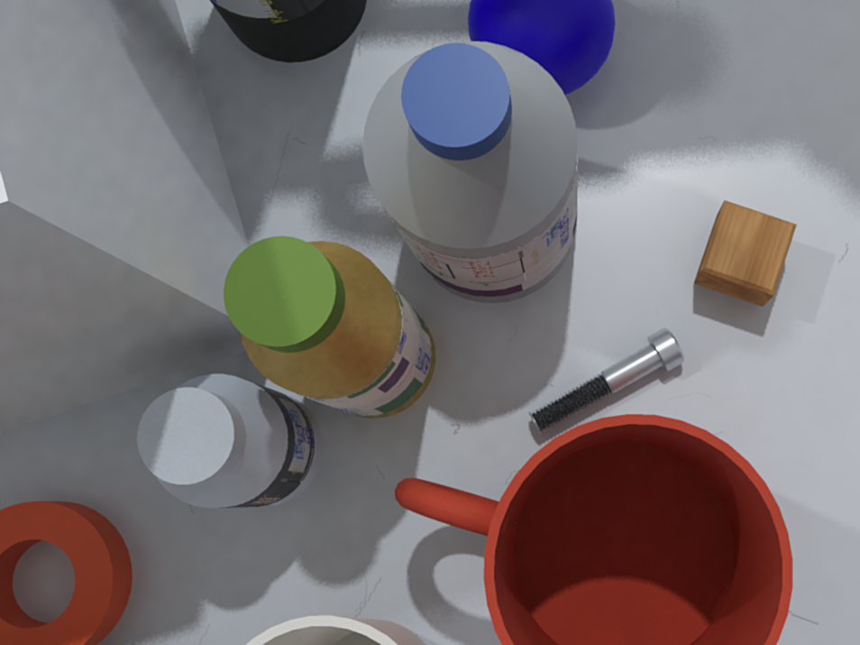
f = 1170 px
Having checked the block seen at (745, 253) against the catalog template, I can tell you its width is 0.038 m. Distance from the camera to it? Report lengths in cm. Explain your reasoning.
Physical span ~ 3.8 cm (from the question)
Edges: (707, 241), (783, 266)
Span in pixels = sqrt((783 - 707)**2 + (266 - 241)**2) = 80 px
Depth = focal length * physical span / span in pixels = 1170 * 3.8 / 80 = 55.6 cm
